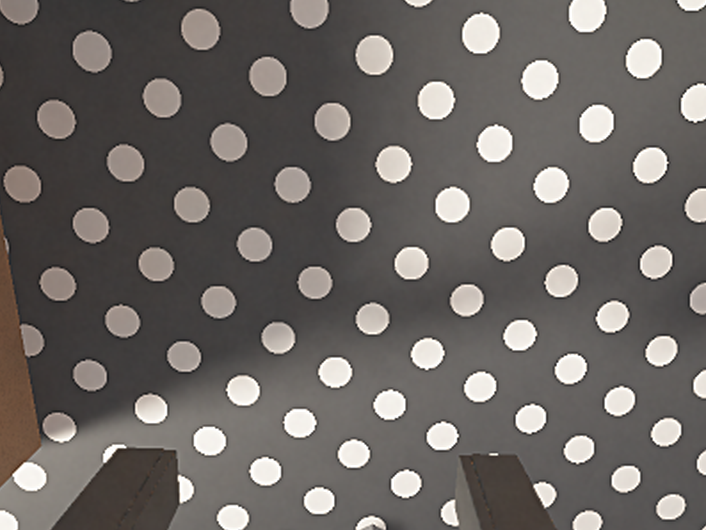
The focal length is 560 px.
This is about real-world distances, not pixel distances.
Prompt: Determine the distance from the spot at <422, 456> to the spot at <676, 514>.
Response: About 88 mm.

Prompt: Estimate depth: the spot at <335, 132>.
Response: About 150 mm.

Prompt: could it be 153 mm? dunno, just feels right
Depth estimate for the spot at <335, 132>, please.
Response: About 150 mm.

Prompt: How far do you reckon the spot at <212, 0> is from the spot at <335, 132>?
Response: About 43 mm.

